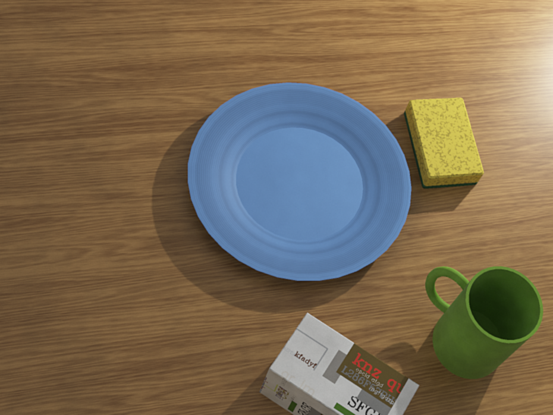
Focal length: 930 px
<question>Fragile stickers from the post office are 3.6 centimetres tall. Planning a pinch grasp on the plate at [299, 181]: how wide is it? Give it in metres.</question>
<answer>Approximately 0.242 m</answer>
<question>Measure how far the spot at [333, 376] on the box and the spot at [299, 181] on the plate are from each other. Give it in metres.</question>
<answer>Approximately 0.25 m</answer>
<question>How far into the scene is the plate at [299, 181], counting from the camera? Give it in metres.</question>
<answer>Approximately 1.019 m</answer>
